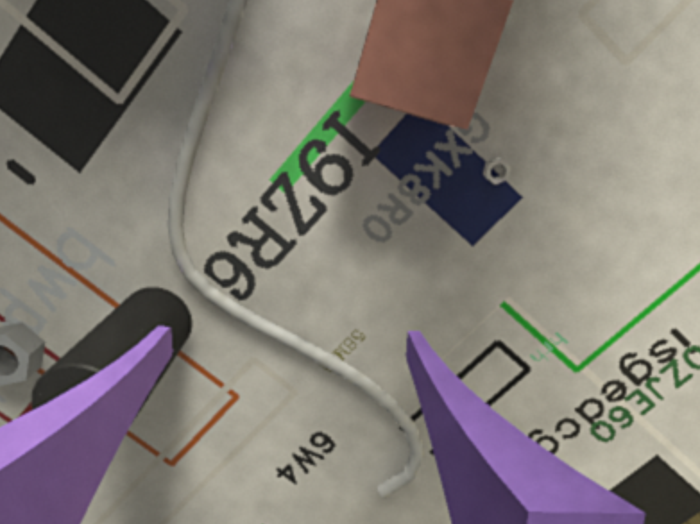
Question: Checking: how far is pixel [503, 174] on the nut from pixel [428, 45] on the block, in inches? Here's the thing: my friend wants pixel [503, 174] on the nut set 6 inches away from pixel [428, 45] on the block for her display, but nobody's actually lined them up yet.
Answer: 3 inches.

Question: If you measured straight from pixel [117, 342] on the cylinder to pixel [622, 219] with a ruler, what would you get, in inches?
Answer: 8.7 inches.

